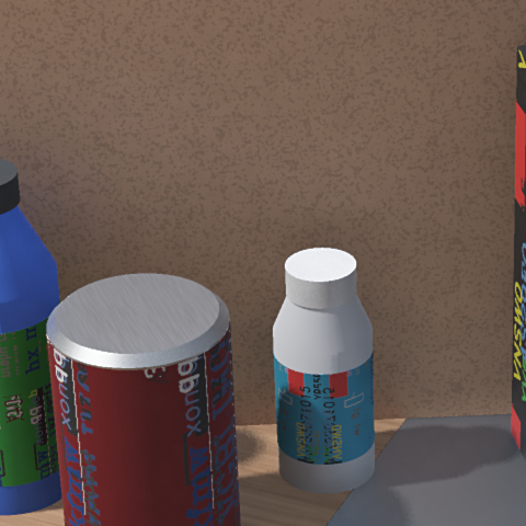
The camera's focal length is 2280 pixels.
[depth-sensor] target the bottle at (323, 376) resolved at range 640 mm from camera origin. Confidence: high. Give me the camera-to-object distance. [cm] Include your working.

Distance from the camera = 64.0 cm (given)
There's nothing to calculate: the depth is 64.0 cm.
